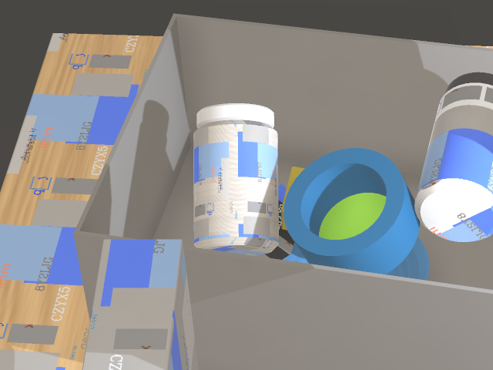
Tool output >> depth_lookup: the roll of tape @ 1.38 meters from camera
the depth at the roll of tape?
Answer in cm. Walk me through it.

Depth ≈ 138.0 cm, as given
Answer: 138.0 cm
